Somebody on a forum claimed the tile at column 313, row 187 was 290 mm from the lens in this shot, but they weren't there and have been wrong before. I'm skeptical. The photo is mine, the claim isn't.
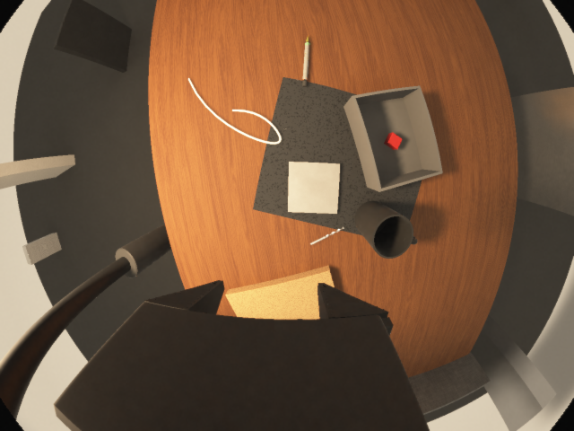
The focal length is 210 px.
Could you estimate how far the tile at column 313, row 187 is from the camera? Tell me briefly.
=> Depth: 382 mm.
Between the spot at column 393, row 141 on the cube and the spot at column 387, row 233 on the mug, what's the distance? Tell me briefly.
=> Around 170 mm.
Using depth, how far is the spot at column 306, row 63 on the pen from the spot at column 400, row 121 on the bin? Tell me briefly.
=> approx 211 mm
